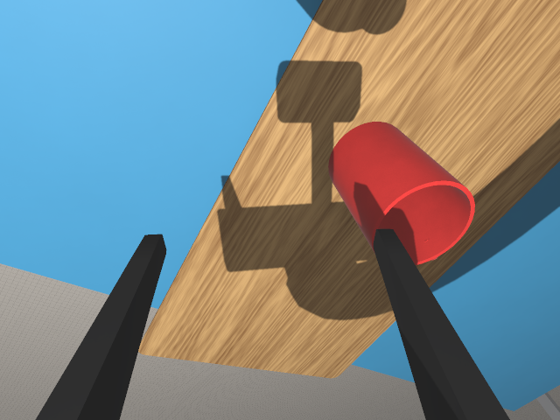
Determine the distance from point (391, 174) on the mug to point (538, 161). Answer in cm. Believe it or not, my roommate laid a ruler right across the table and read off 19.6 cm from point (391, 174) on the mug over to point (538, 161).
19.6 cm
